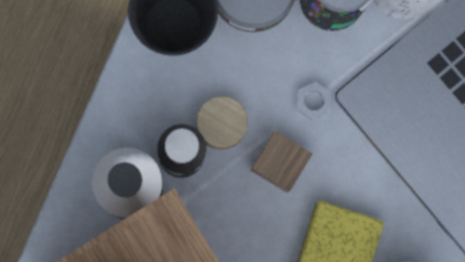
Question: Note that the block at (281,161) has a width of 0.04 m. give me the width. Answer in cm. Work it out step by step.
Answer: Actual size ≈ 4.0 cm (given)
Answer: 4.0 cm
